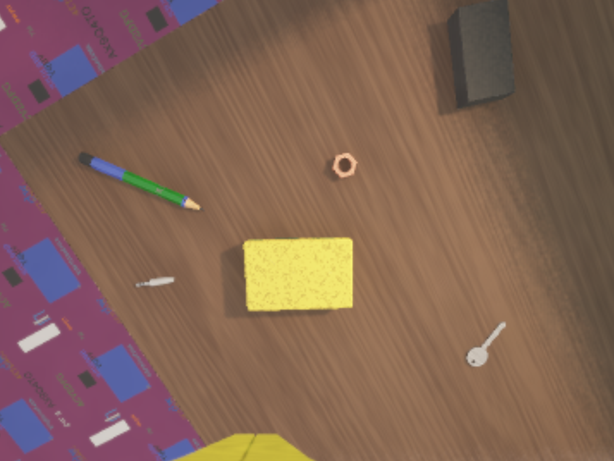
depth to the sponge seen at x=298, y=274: 37 centimeters
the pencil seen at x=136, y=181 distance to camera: 39 centimeters
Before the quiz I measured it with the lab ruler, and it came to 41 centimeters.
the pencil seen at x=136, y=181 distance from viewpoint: 41 centimeters
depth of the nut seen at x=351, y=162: 41 centimeters
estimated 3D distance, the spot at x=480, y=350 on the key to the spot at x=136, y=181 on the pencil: 39 centimeters
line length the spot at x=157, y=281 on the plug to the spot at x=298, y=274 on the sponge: 15 centimeters
